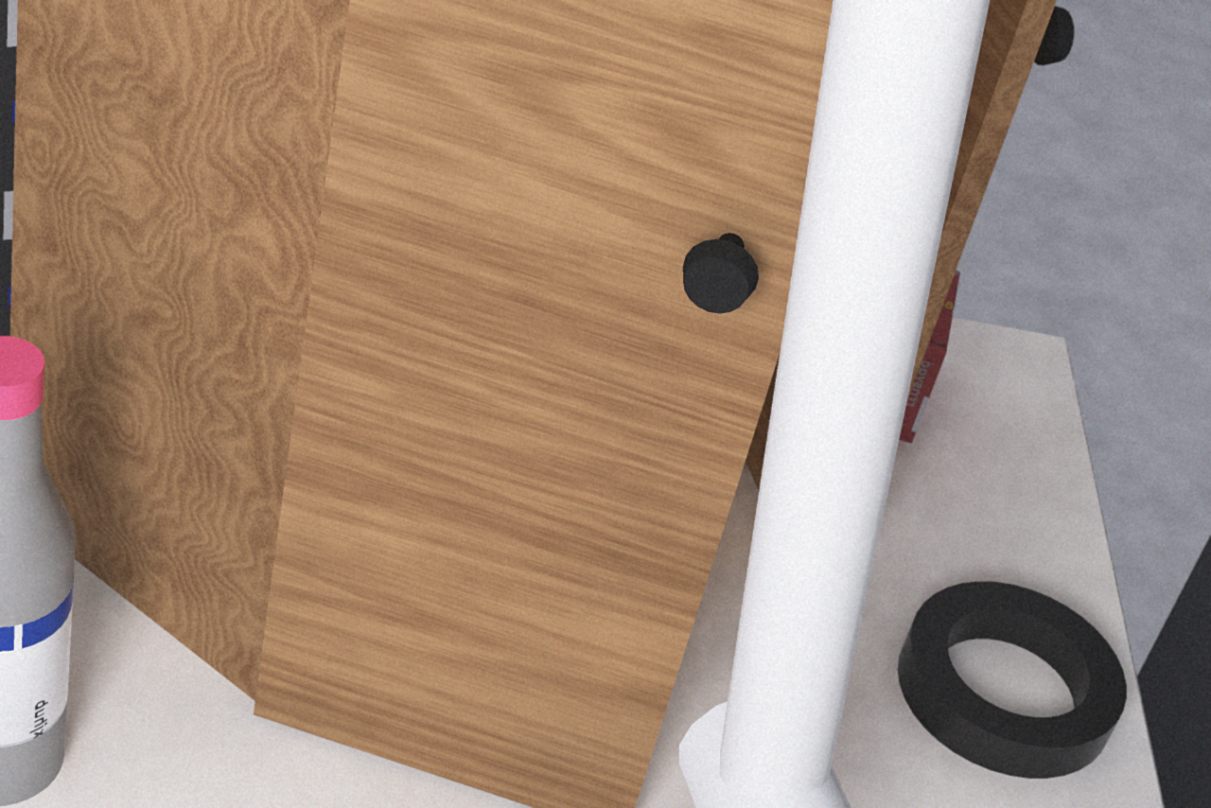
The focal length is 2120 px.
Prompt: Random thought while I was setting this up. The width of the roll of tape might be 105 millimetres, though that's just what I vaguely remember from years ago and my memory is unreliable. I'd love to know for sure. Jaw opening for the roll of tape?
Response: 113 millimetres

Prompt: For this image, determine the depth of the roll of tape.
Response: 1061 millimetres

